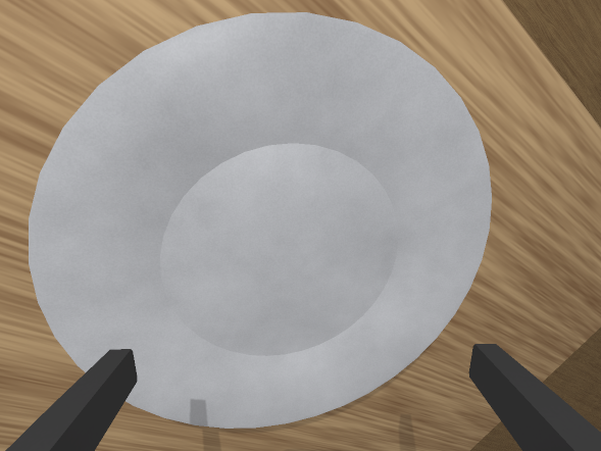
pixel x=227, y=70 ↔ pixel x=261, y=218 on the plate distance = 2.7 inches.
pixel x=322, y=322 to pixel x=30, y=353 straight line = 6.3 inches.
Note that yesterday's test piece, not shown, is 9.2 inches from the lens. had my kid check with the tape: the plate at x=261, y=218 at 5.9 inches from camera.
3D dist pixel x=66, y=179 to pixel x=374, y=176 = 4.9 inches.
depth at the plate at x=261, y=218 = 5.9 inches.
